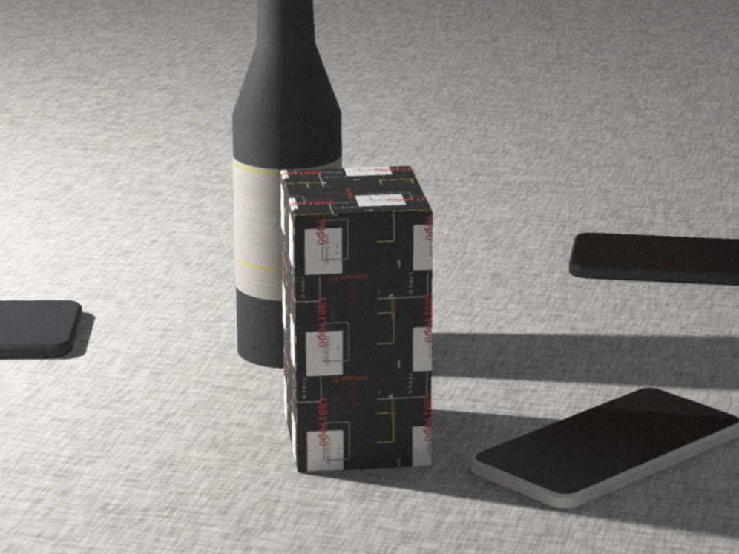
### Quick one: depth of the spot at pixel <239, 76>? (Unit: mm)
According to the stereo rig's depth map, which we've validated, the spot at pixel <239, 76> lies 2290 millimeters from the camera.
2290 millimeters

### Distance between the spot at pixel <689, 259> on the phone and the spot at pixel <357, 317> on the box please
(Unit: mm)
454 millimeters

